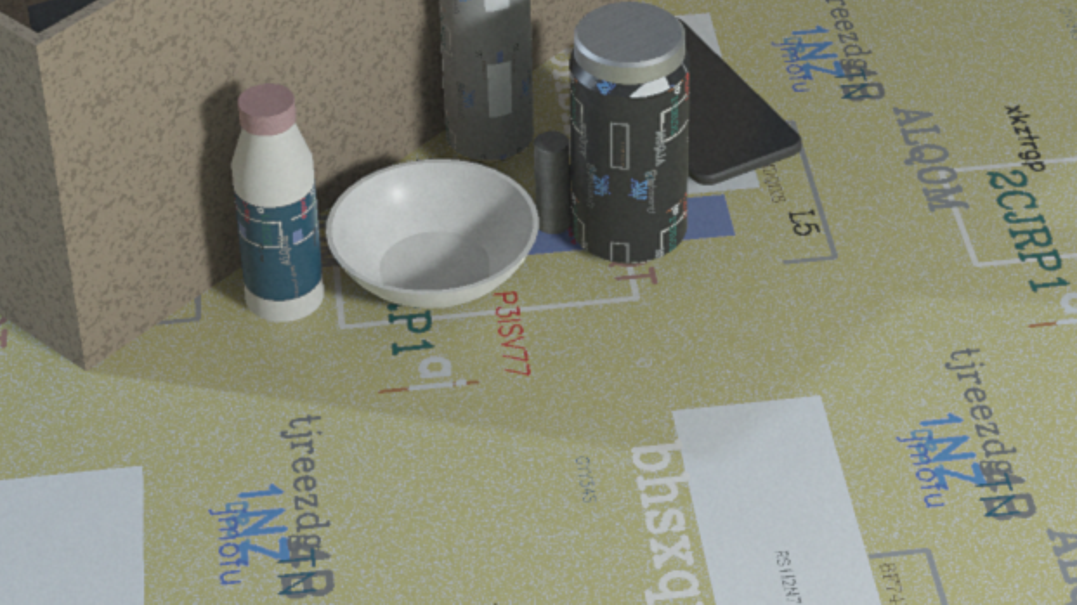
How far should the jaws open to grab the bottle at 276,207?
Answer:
Approx. 0.04 m.
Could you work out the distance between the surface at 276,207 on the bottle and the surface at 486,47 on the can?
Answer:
Approx. 0.18 m.
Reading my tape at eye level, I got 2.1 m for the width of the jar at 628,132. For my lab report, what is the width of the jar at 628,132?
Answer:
It looks closer to 0.06 m, so I'd double-check that 2.1 m.
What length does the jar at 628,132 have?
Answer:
Approx. 0.15 m.
